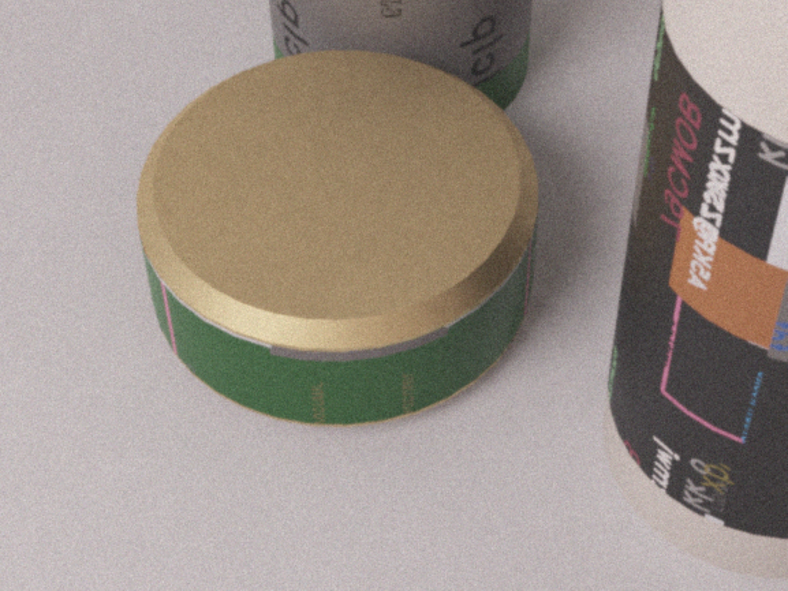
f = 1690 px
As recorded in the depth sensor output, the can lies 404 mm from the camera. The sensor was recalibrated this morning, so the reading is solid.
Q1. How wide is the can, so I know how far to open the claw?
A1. 96 mm wide.

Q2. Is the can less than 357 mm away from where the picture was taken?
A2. no

